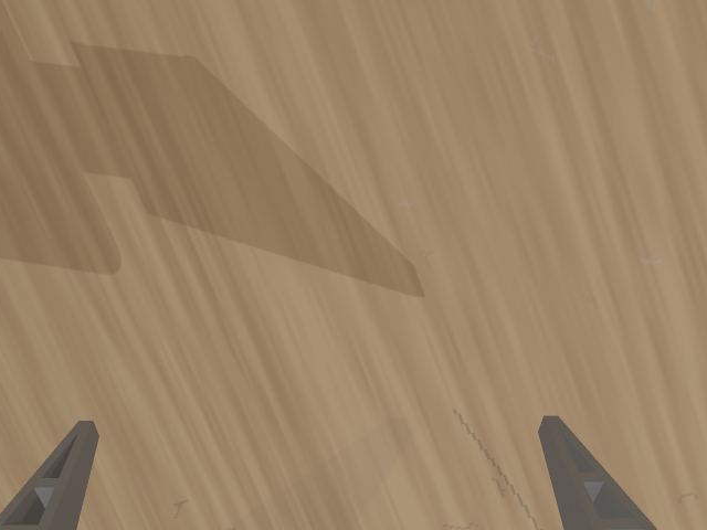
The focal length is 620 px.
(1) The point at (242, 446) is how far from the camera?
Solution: 7 in
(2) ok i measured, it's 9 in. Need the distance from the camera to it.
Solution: 9 in
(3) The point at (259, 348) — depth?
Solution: 9 in
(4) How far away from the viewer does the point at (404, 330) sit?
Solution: 8 in
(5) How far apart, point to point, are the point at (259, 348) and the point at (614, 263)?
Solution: 5 in
